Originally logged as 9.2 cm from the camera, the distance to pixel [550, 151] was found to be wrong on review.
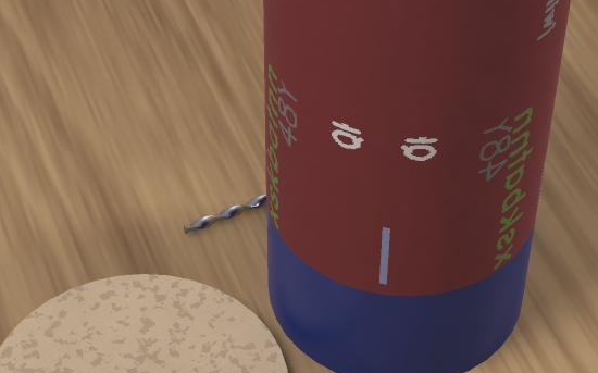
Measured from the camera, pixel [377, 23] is 37.9 cm away.
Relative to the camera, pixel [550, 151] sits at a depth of 54 cm.
